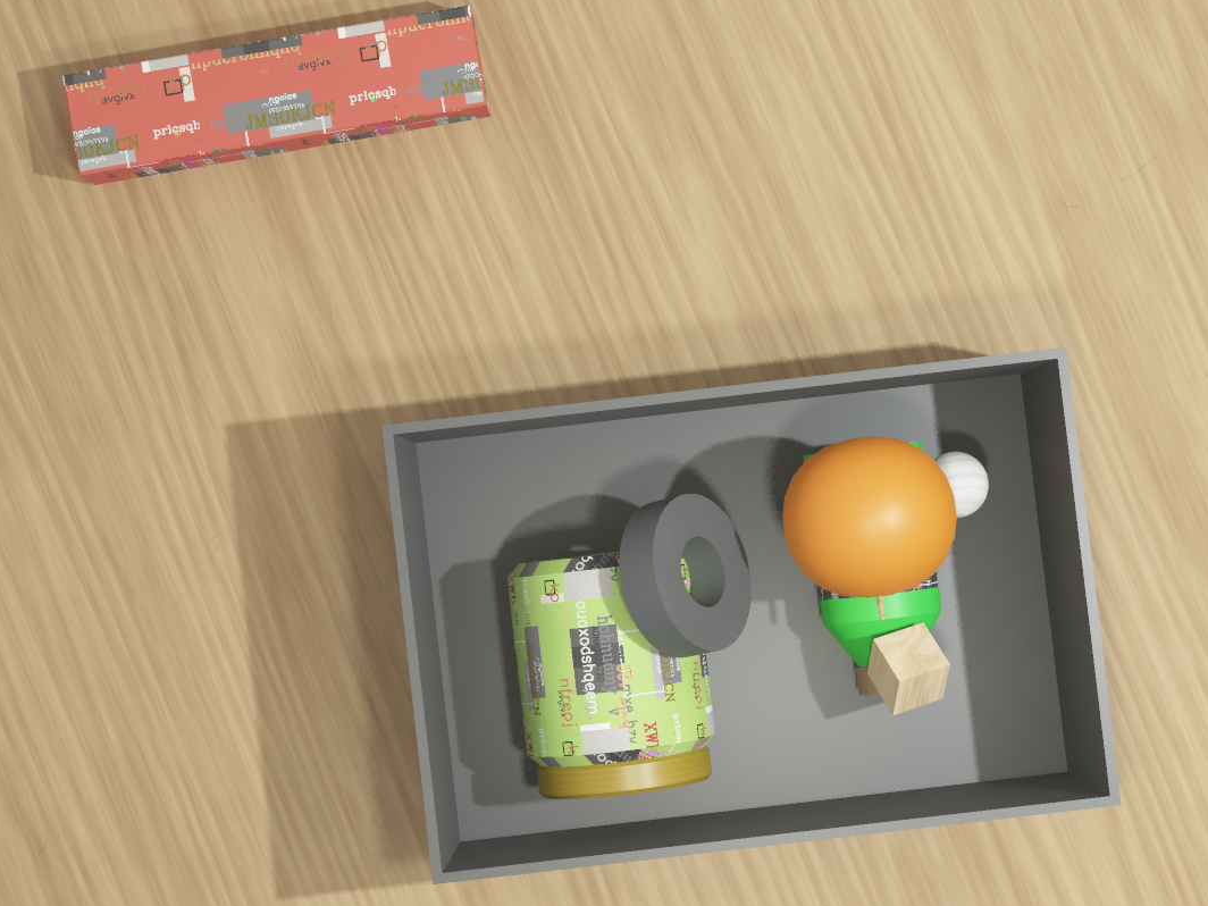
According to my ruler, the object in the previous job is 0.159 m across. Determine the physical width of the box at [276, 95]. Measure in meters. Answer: My estimate is 0.053 m.
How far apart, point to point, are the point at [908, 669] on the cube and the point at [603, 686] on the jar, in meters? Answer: About 0.137 m.
